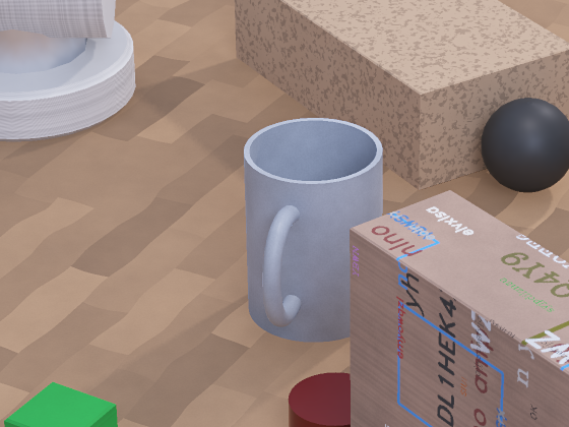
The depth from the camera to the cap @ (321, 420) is 115 cm.
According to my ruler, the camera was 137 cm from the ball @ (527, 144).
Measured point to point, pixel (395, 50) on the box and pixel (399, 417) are 40 cm apart.
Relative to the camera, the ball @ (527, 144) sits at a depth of 137 cm.
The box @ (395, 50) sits 143 cm from the camera.
